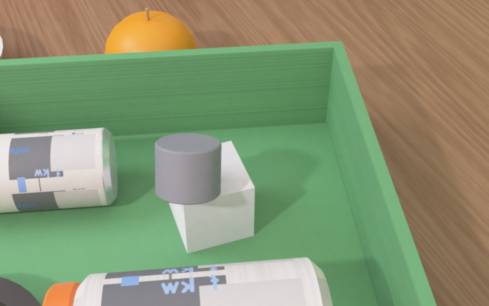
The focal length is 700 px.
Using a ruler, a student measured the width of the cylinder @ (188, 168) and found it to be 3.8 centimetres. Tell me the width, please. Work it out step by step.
Actual span ≈ 3.8 cm (given)
There's nothing to calculate: the width is 3.8 cm.
